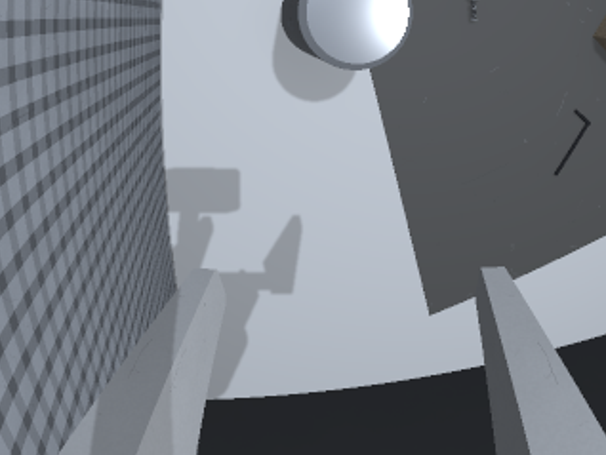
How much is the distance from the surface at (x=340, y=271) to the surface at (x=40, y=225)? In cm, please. 28.9
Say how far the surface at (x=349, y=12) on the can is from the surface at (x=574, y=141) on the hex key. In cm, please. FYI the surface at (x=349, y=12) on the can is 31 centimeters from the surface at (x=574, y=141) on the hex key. 31
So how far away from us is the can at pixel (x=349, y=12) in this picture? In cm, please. 24.3
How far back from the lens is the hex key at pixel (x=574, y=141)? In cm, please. 42.8
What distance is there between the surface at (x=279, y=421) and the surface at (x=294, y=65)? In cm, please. 43.6
